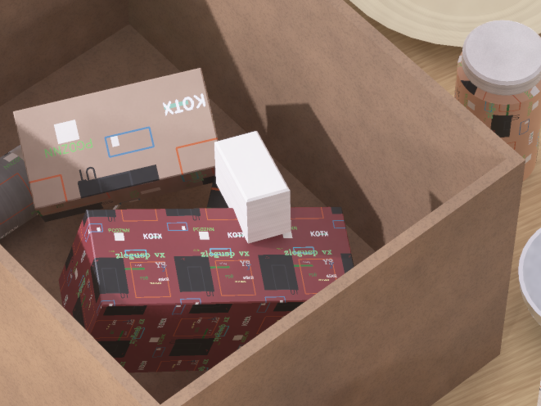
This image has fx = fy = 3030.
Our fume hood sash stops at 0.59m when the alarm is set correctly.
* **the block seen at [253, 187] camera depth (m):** 1.92
